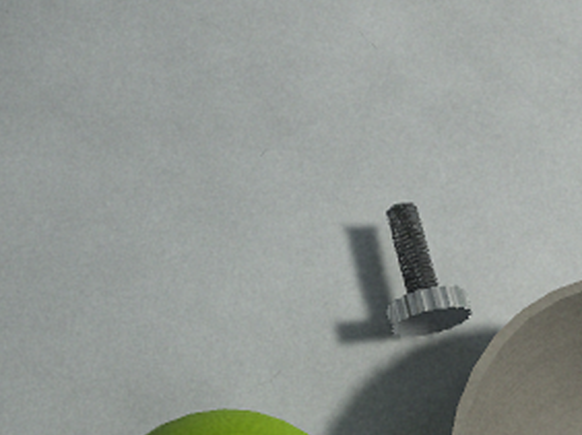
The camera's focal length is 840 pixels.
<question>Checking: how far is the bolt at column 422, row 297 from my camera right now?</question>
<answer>24.2 cm</answer>
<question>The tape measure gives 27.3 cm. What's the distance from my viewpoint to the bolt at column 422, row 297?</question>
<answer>27.3 cm</answer>
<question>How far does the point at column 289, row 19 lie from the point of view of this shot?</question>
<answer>35.1 cm</answer>
